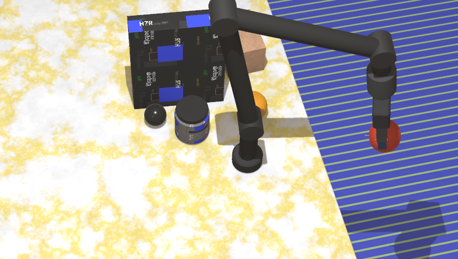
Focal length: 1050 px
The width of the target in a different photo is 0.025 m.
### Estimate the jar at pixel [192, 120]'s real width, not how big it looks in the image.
0.09 m

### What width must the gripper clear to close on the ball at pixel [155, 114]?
0.05 m

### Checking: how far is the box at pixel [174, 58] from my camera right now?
2.55 m

